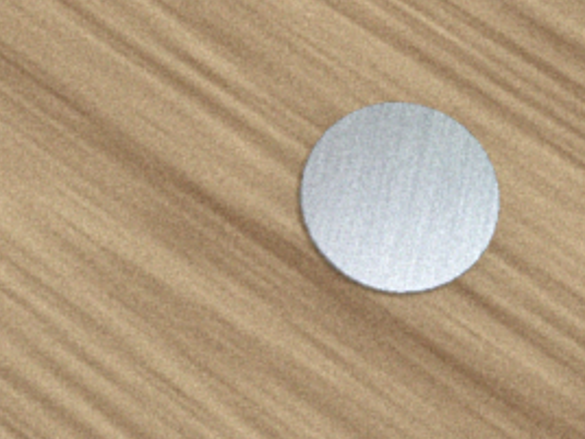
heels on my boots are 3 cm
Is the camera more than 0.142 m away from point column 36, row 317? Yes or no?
yes
